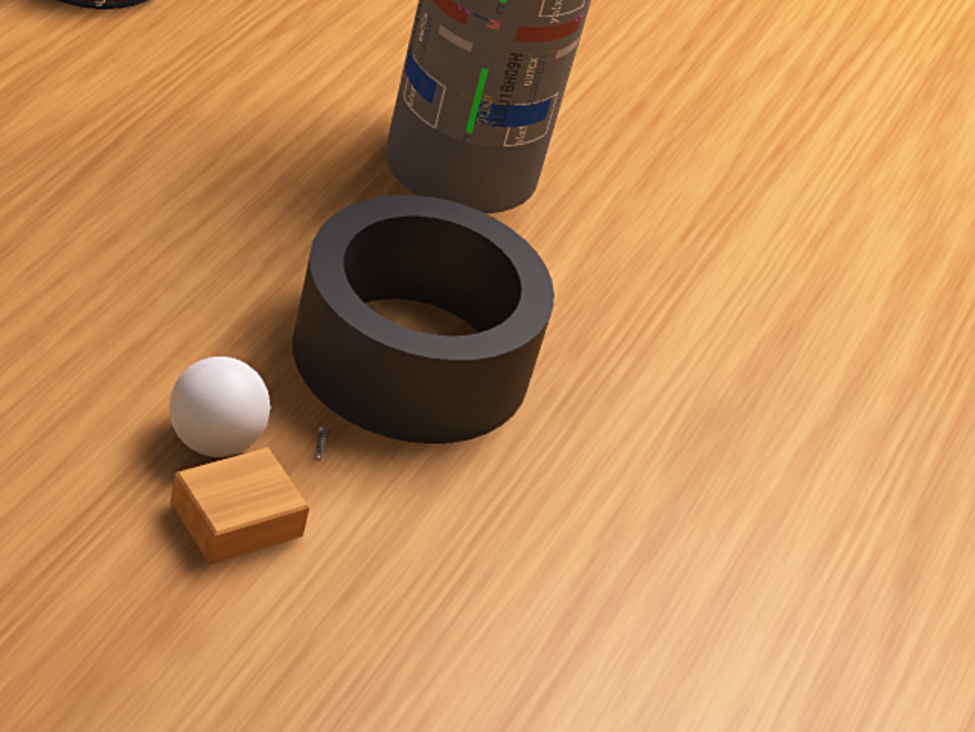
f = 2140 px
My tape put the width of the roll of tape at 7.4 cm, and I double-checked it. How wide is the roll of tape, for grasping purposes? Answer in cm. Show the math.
True size ≈ 7.4 cm (given)
So the width is 7.4 cm.
